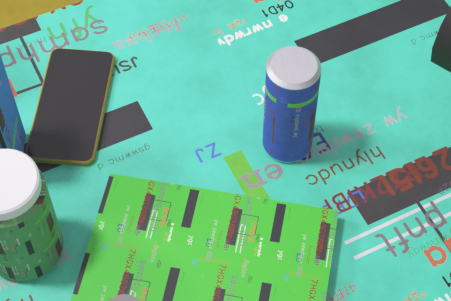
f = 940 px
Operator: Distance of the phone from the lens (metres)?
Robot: The phone sits about 1.016 meters away.
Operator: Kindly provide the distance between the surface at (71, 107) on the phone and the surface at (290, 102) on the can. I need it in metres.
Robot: 0.259 meters
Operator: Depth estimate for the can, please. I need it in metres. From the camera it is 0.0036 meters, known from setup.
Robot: That 0.0036 meters doesn't fit this picture. I'd estimate 0.904 meters.
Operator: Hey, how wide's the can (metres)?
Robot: Close to 0.052 meters.
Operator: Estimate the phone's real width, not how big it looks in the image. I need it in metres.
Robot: Roughly 0.074 meters.
